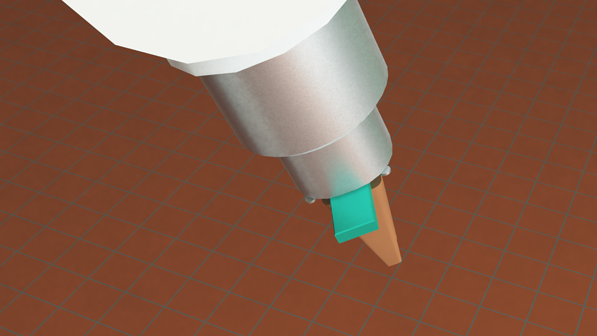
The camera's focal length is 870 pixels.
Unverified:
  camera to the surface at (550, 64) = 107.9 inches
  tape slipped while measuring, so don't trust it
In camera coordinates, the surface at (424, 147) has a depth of 45.1 inches.
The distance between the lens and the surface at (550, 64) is 52.4 inches.
